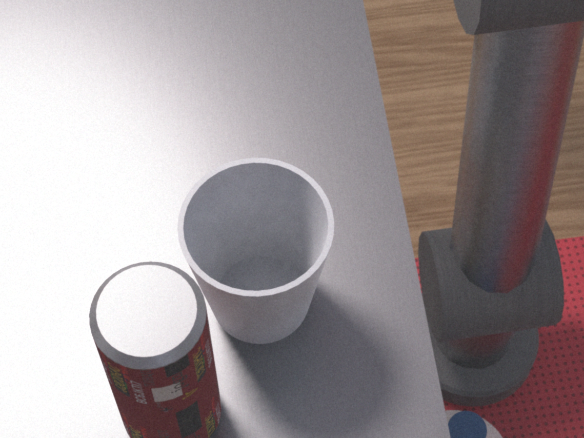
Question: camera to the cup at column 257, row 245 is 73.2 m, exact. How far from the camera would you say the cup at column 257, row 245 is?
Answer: 73.2 m can't be right. It looks like about 73.2 centimetres.

